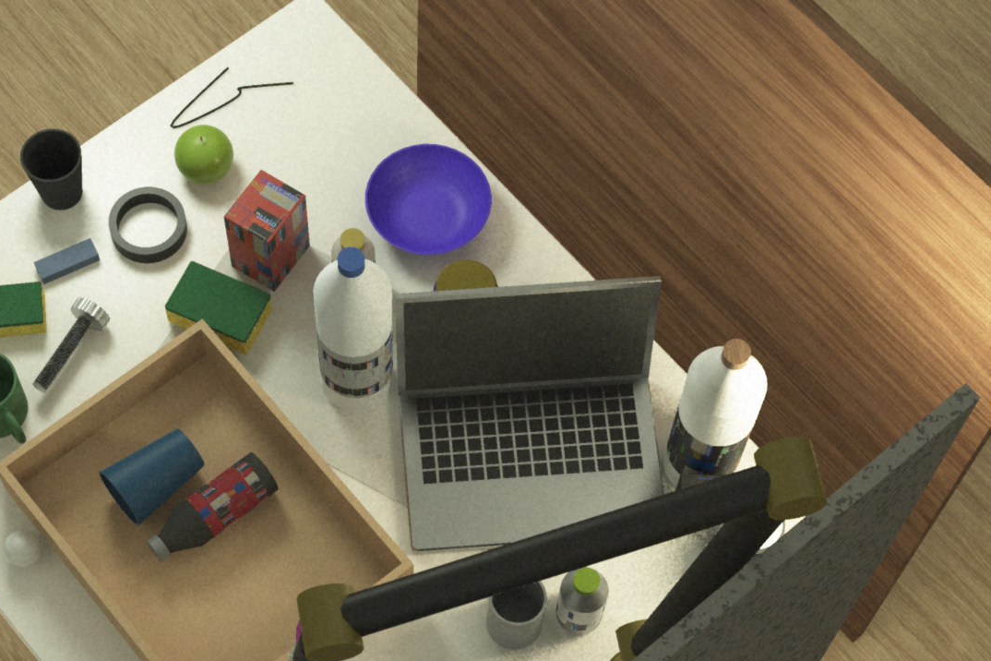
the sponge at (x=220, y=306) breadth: 7 centimeters
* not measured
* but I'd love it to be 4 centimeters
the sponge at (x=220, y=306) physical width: 7 centimeters
